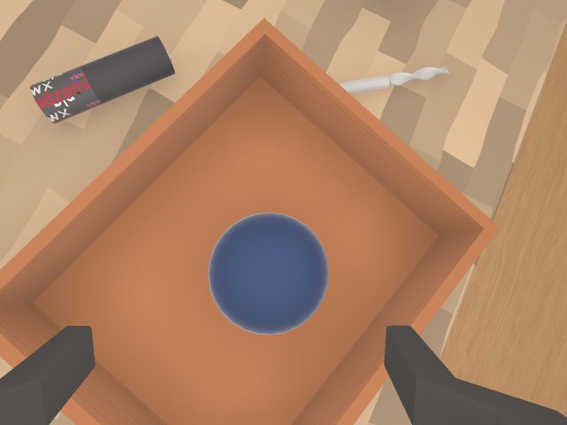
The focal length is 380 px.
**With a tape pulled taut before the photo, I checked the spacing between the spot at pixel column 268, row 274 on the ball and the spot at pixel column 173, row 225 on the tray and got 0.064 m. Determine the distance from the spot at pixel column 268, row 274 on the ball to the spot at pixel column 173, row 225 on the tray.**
0.064 m

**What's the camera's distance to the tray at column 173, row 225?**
0.167 m

